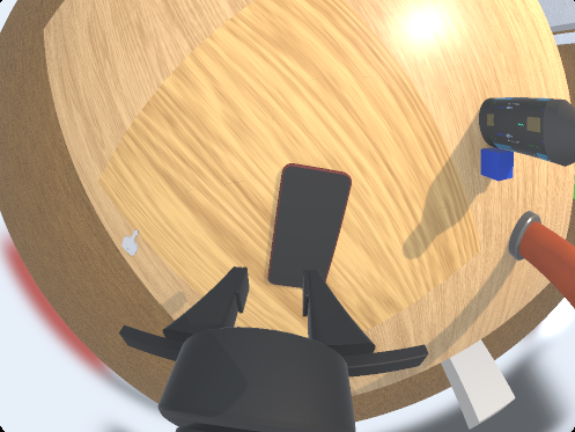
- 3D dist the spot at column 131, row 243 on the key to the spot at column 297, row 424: 317mm
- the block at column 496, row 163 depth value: 173mm
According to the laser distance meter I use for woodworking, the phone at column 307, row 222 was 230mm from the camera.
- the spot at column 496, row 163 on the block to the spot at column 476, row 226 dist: 100mm
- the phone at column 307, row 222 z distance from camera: 230mm
